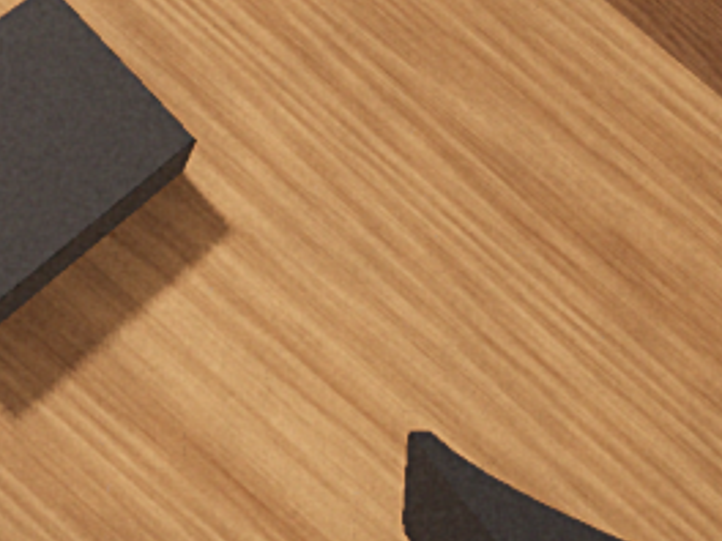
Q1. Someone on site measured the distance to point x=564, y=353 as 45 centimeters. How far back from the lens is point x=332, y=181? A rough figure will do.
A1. The camera is 43 centimeters from point x=332, y=181.

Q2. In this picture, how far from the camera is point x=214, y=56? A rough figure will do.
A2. 43 centimeters from the camera.

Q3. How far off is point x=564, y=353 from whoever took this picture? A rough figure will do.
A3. No need to estimate: it's 45 centimeters.

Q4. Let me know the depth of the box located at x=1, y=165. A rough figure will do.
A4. 35 centimeters from the camera.

